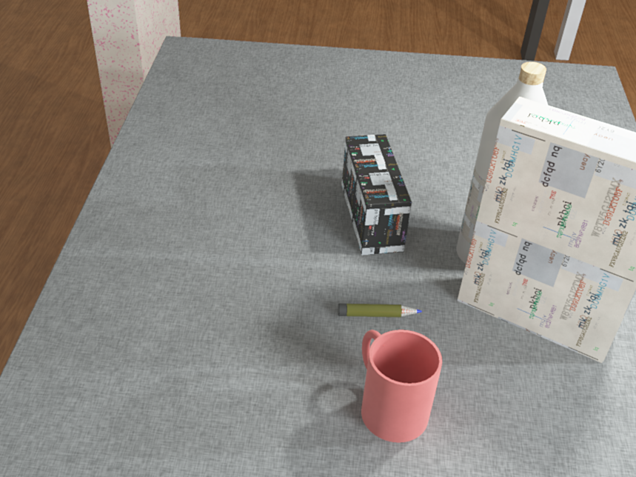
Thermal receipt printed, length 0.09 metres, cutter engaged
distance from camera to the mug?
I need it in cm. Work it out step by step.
Physical size ≈ 8.0 cm
Edges: (365, 385), (435, 386)
Size in pixels = √((435 - 365)² + (386 - 385)²) = 70 px
Focal length ≈ 780 px
Distance = focal length × physical size / size in pixels = 780 × 8.0 / 70 = 89.1 cm
